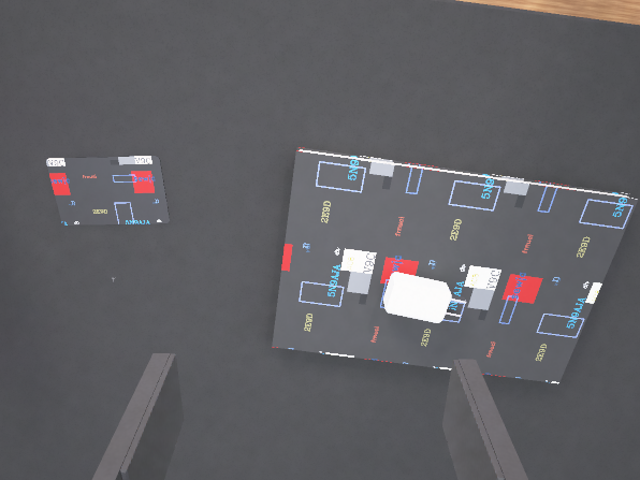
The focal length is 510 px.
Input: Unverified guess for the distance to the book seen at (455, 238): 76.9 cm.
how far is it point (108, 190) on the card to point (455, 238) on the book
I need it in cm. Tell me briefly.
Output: 26.7 centimeters or so.
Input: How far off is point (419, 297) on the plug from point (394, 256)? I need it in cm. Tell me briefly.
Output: Looks like 3.7 centimeters.
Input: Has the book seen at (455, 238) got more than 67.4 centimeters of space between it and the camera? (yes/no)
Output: no
